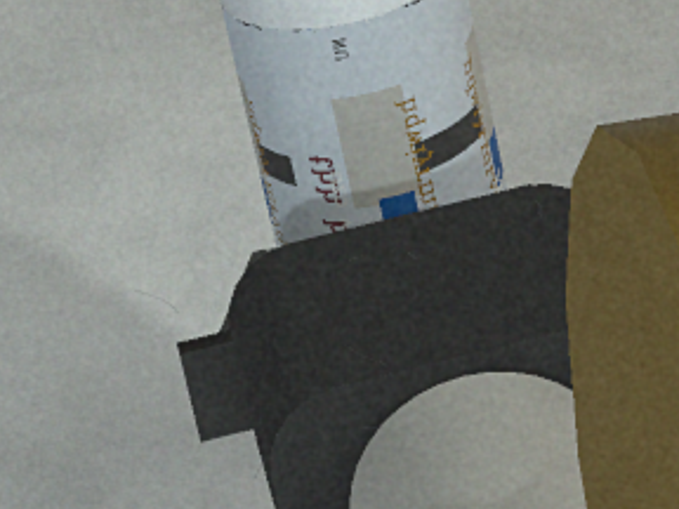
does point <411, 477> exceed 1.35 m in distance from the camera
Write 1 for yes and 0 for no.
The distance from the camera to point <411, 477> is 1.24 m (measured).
0
